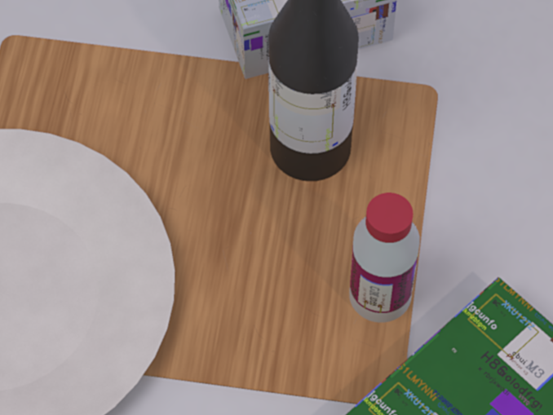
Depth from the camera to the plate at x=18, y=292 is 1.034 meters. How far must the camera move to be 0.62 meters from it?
That comes to 0.414 meters.
